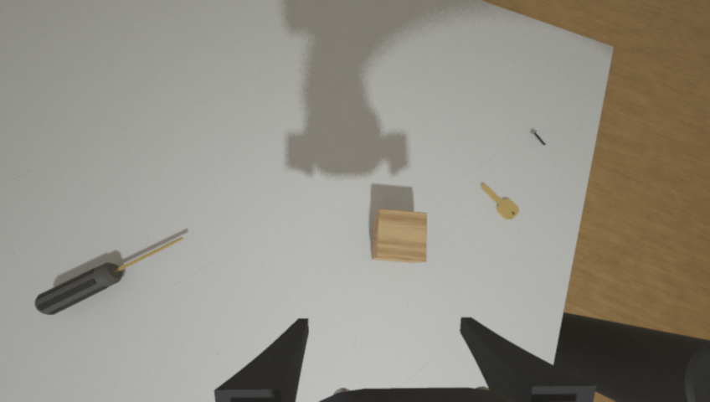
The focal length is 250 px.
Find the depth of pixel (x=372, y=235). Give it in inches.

Around 10.2 in.

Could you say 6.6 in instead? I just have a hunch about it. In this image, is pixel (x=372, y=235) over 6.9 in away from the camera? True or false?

True.

